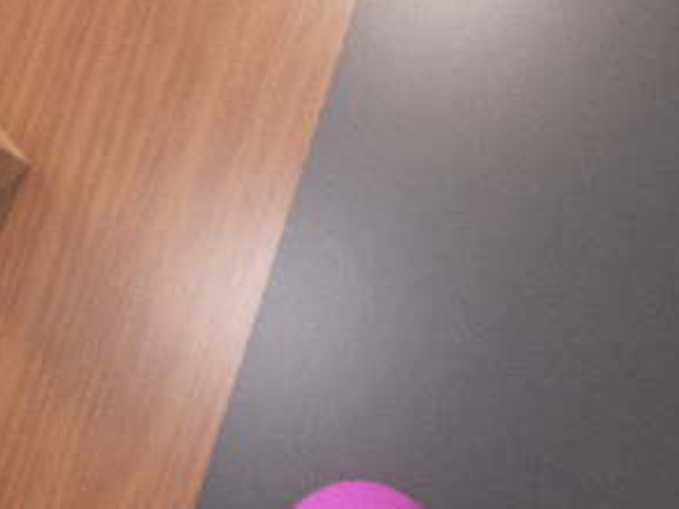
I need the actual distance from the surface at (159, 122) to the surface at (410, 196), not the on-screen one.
The straight-line distance between the surface at (159, 122) and the surface at (410, 196) is 0.077 m.
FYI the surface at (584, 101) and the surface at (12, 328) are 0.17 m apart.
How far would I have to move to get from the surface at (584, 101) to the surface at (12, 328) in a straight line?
Taking depth into account, the surface at (584, 101) and the surface at (12, 328) are 0.17 m apart.
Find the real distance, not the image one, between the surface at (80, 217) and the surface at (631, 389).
Between the surface at (80, 217) and the surface at (631, 389), the distance is 0.156 m.
